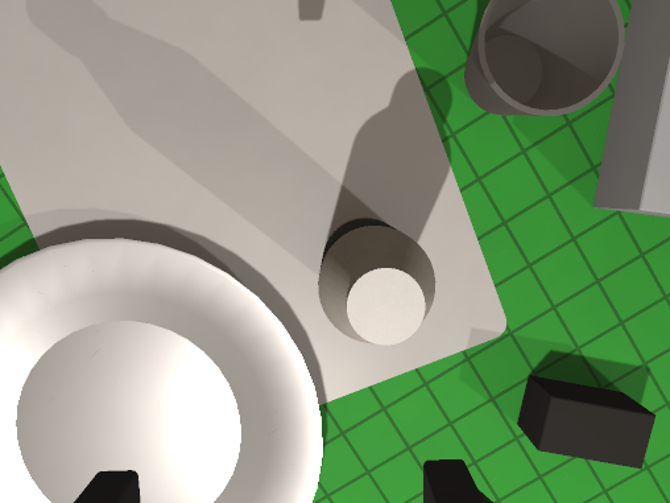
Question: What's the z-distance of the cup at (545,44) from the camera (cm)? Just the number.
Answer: 36.5

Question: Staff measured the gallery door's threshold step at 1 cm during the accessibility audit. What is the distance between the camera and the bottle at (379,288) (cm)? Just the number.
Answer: 22.7

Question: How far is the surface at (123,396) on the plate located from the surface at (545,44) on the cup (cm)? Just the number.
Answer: 35

